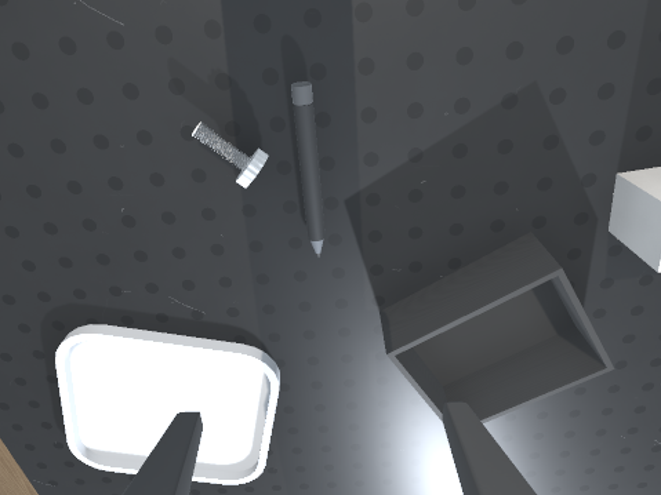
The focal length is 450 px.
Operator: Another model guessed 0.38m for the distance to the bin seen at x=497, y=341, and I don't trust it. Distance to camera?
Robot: 0.415m
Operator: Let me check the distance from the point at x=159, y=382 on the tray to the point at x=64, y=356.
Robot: 0.088m
